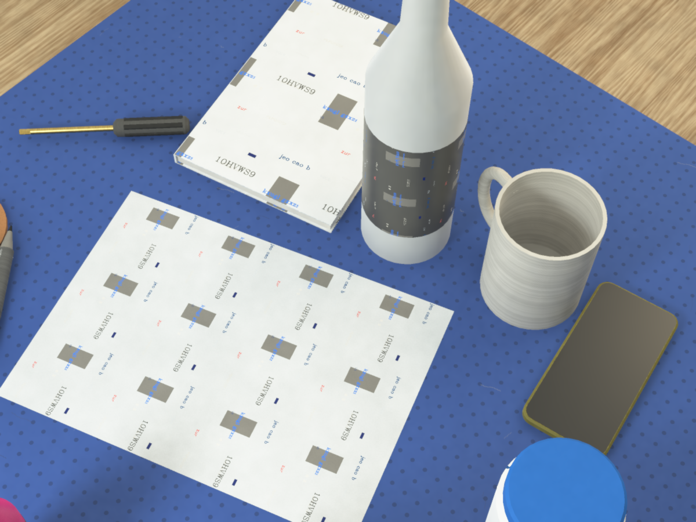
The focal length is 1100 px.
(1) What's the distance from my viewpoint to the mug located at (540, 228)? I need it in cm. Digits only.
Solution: 89.2
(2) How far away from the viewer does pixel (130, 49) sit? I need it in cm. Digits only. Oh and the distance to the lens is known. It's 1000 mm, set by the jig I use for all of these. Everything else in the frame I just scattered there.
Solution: 100
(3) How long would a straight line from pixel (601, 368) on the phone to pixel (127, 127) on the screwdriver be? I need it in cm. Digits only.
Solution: 43.9
